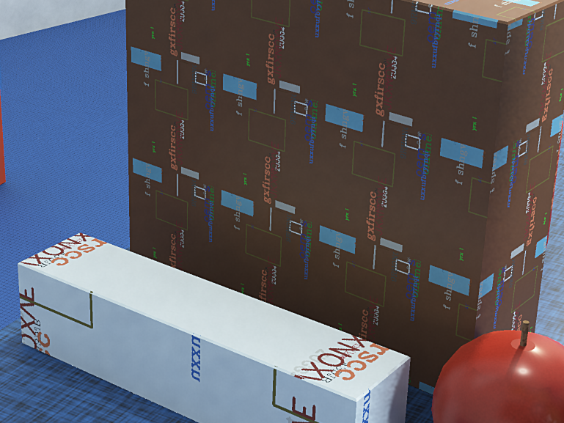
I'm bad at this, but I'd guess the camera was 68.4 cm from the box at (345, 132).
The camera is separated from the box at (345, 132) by 55.6 cm.
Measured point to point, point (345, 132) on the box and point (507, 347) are 12.1 cm apart.
